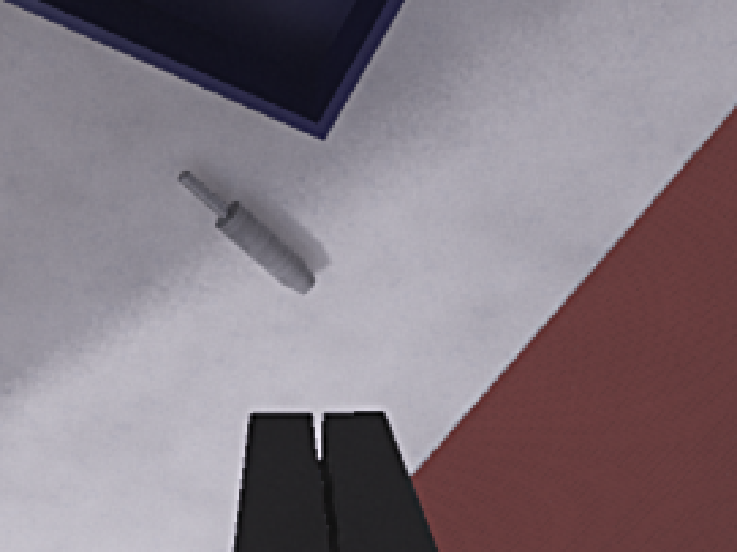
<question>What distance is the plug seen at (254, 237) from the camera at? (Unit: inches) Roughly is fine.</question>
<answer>16 inches</answer>
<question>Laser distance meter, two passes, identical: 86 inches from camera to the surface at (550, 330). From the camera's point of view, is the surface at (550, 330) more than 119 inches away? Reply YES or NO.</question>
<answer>NO</answer>
